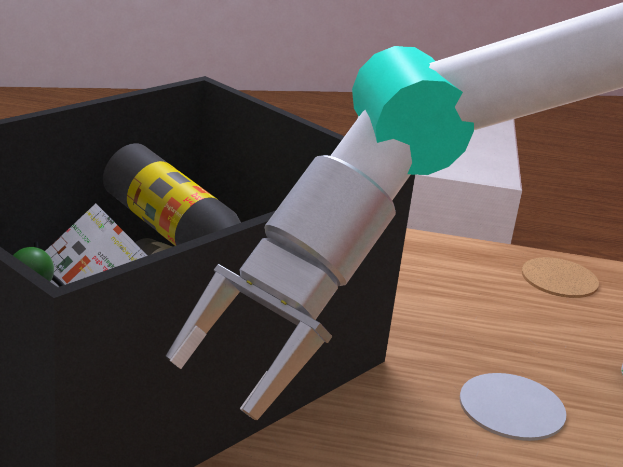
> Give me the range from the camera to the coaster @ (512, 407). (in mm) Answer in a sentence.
Relative to the camera, the coaster @ (512, 407) sits at a depth of 1004 mm.
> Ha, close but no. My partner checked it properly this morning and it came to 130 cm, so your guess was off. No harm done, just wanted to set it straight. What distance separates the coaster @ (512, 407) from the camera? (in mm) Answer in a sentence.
Along the camera's viewing axis, the coaster @ (512, 407) is 1300 mm out.
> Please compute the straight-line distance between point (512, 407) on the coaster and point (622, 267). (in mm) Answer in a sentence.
A straight line from point (512, 407) on the coaster to point (622, 267) would be 503 mm long.
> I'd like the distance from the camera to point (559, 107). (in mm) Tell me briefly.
In camera coordinates, point (559, 107) has a depth of 5530 mm.
